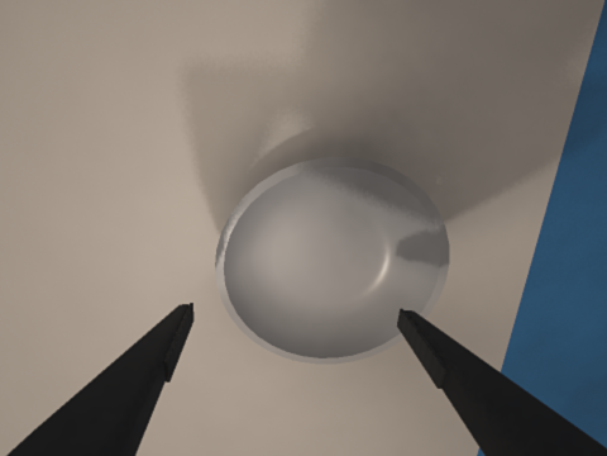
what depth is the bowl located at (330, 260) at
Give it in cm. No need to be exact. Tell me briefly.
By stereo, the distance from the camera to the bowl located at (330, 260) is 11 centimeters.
Along the camera's viewing axis, the bowl located at (330, 260) is 11 centimeters out.

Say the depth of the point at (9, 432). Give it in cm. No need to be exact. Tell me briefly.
In camera coordinates, the point at (9, 432) has a depth of 13 centimeters.

